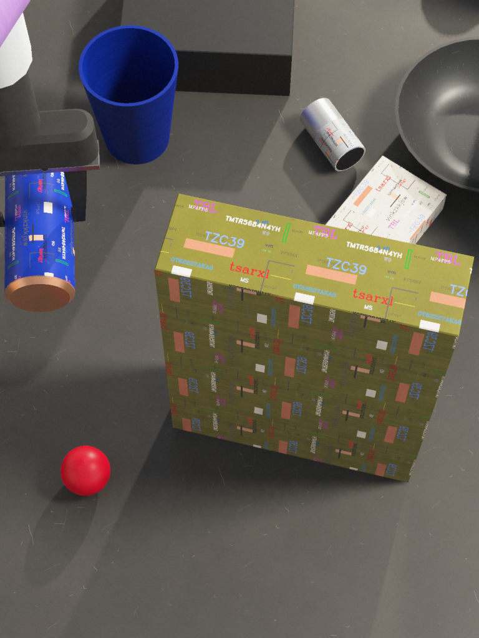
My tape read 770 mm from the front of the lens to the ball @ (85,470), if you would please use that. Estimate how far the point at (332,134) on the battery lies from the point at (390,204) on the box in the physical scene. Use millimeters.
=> 62
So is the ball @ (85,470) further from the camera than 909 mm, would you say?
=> no
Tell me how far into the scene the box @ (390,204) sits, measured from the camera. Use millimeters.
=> 858
